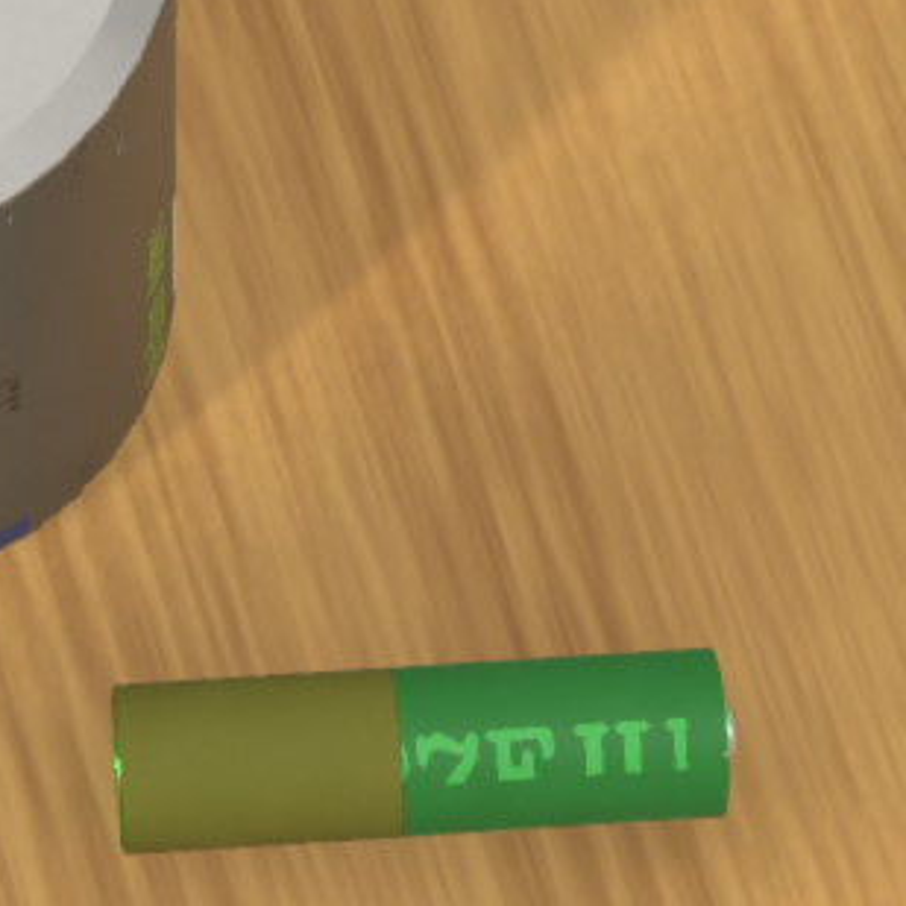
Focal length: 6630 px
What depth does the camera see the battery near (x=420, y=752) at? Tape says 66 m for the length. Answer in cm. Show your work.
66 m can't be right, so I'll go by the picture.
Actual size ≈ 6.6 cm
Opposite edges: (115, 770), (735, 731)
Size in the image = √((735 - 115)² + (770 - 731)²) = 621 px
Distance = focal length · actual size / size in the image = 6630 · 6.6 / 621 = 70.5 cm
